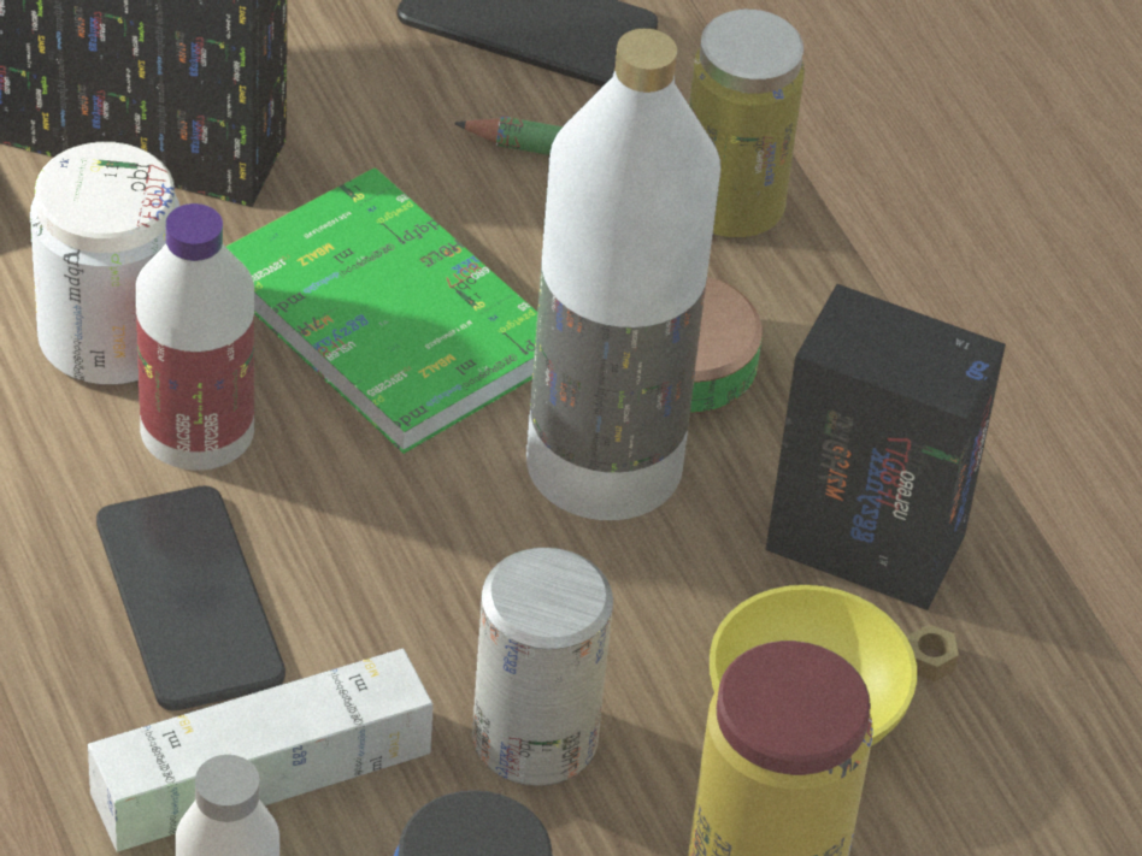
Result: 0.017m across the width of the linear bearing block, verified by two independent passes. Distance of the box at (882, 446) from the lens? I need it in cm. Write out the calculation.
Actual size ≈ 10.7 cm
Endpoints: (784, 426), (978, 467)
Apparent size = √((978 - 784)² + (467 - 426)²) = 198 px
Focal length ≈ 3860 px
Distance = focal length · actual size / apparent size = 3860 · 10.7 / 198 = 208.6 cm
